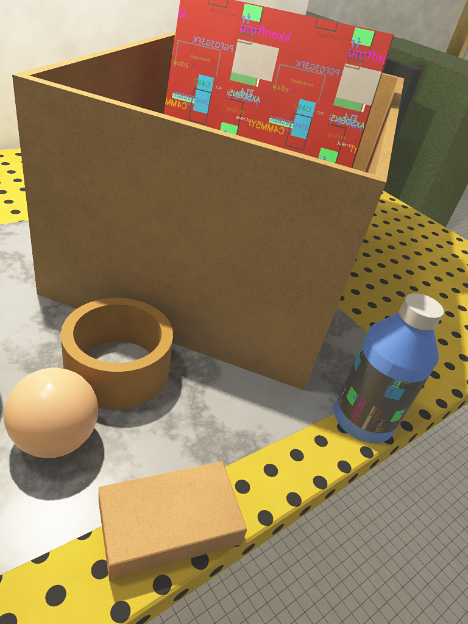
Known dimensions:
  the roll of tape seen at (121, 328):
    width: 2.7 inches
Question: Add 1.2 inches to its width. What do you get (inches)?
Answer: 3.9 inches

